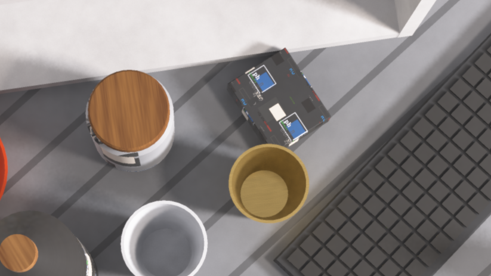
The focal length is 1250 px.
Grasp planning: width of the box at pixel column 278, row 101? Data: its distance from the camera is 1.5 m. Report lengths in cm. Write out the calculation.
Distance = 150.0 cm (your figure)
Opposite edges: (248, 121), (308, 82)
Apparent size = √((308 - 248)² + (121 - 82)²) = 72 px
Physical size = distance × apparent size / focal length = 150.0 × 72 / 1250 = 8.6 cm
